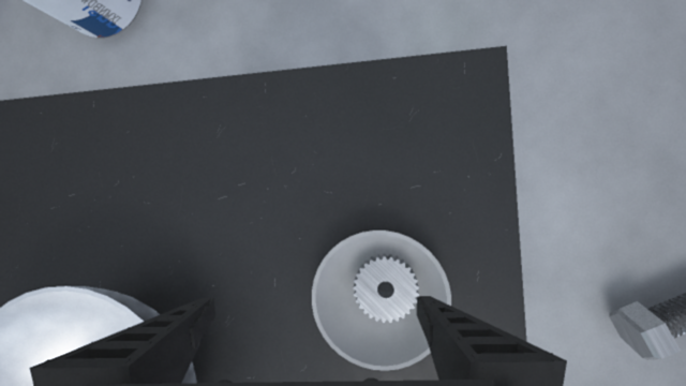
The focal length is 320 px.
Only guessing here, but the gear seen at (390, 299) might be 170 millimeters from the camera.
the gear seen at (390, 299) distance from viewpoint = 221 millimeters.
